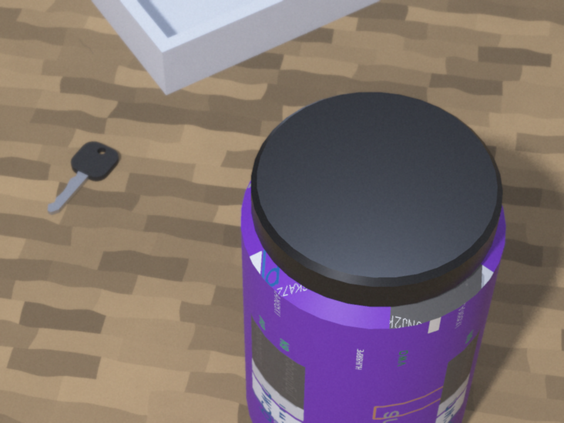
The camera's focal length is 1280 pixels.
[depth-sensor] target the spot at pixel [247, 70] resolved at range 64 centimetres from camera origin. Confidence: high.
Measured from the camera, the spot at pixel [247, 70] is 64 centimetres away.
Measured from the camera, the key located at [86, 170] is 59.5 centimetres away.
